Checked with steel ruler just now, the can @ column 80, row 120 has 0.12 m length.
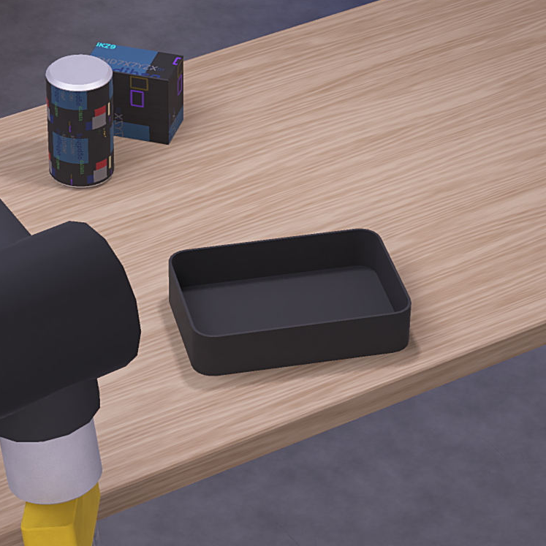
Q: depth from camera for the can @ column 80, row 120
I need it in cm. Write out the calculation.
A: Actual size = 12.0 cm (your figure)
Edges: (78, 54), (82, 187)
Apparent size = √((82 − 78)² + (187 − 54)²) = 133 px
Focal length ≈ 2560 px
Depth = focal length × actual size / apparent size = 2560 × 12.0 / 133 = 231.0 cm
